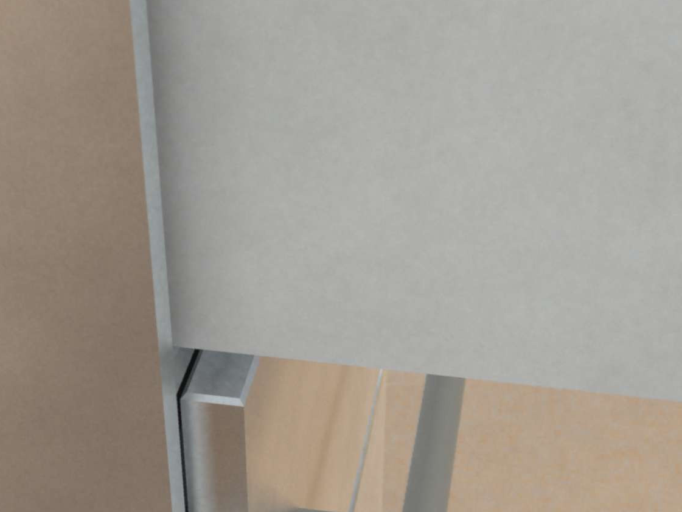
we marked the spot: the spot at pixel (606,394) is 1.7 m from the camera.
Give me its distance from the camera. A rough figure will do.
The camera is 1.7 m from the spot at pixel (606,394).
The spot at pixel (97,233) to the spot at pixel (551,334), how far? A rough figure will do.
Straight line: 0.06 m.
